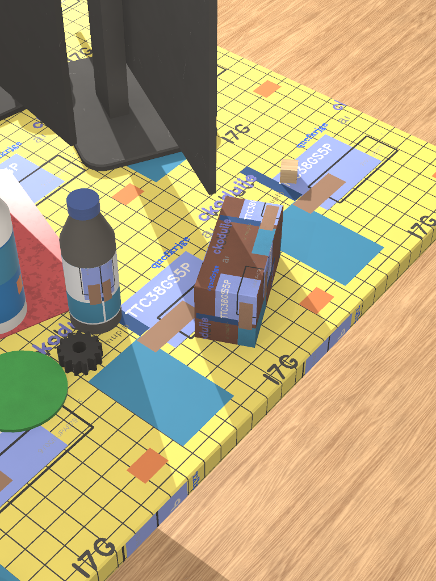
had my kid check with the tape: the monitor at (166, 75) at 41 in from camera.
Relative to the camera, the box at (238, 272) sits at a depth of 37.7 in.
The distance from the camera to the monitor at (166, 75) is 41 in.
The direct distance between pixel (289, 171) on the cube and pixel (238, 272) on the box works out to 8.6 in.
